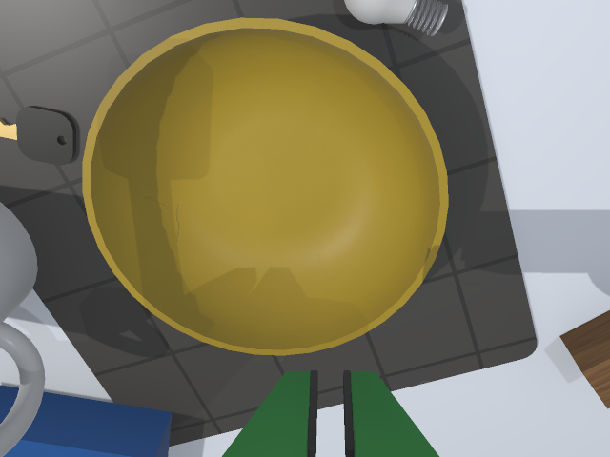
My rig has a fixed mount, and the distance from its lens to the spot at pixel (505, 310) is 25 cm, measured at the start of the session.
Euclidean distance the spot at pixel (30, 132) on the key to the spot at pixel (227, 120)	8 cm
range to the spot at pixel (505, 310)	25 cm
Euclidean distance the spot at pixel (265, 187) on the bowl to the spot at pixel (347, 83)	6 cm
